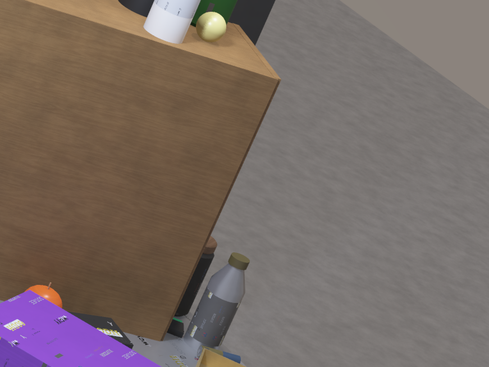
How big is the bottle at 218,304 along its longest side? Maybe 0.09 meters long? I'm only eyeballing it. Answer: 0.15 meters
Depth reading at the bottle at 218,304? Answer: 3.41 meters
